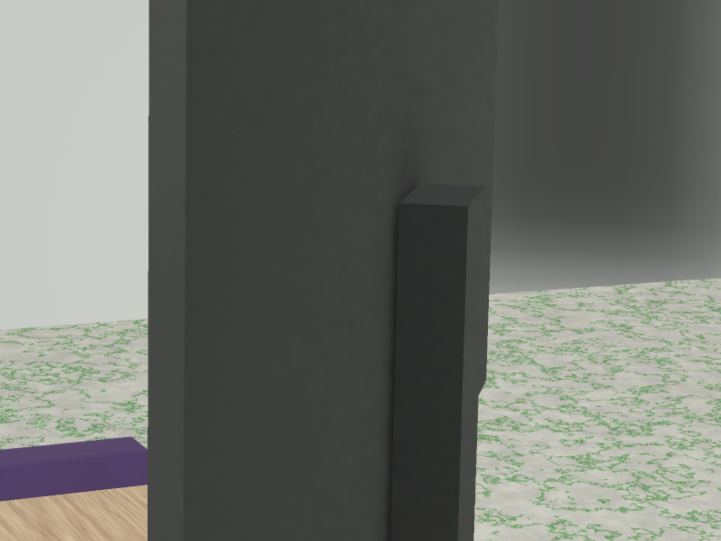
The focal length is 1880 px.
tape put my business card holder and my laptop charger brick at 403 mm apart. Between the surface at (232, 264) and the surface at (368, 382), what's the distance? 206 mm
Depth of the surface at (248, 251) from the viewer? 451 mm
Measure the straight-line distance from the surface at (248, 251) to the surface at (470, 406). 272 mm
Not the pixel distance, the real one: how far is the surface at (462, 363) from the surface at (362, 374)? 66 mm
